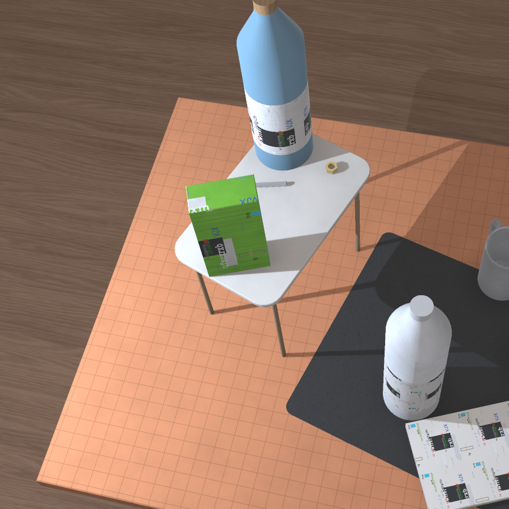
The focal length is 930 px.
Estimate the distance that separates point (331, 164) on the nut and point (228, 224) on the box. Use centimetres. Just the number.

25

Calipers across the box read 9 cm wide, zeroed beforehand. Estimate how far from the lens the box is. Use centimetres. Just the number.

123

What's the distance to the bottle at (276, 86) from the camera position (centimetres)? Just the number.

125

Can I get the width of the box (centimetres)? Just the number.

9

